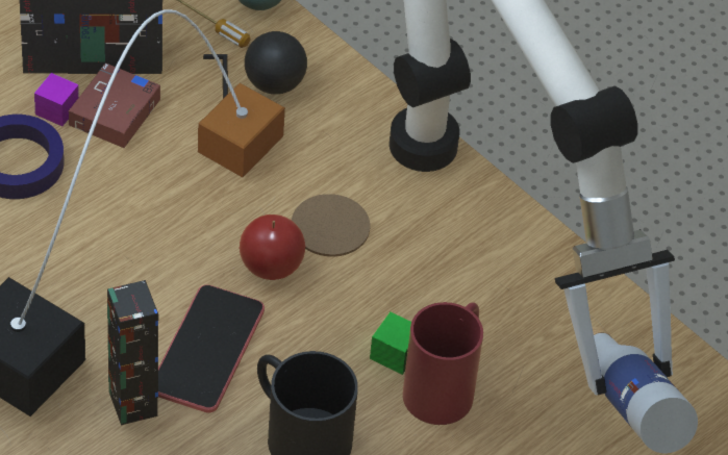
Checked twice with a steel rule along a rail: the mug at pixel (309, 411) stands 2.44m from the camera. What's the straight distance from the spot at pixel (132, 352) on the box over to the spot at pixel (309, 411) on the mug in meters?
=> 0.19m.
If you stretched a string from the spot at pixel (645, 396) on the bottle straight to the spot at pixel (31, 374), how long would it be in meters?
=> 0.53m.
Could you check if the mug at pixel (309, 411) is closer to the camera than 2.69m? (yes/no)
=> Yes.
